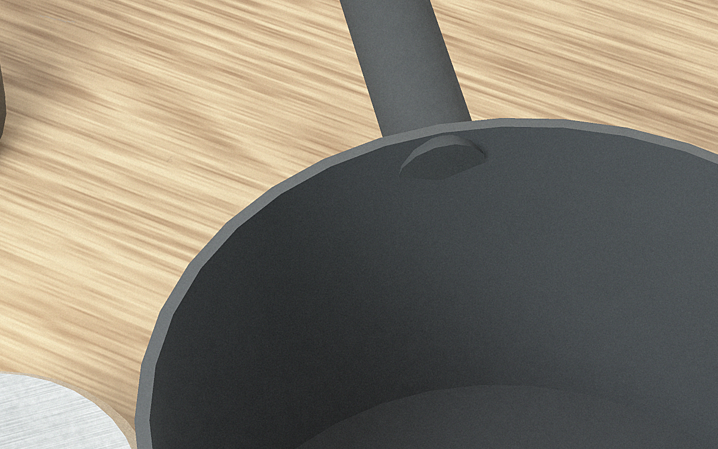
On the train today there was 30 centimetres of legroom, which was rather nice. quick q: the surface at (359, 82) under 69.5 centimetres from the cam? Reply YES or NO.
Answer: YES
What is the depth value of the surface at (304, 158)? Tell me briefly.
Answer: Looks like 56.8 centimetres.
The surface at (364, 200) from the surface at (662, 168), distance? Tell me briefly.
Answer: That's roughly 7 centimetres.
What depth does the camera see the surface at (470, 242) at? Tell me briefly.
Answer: Maybe 46.3 centimetres.
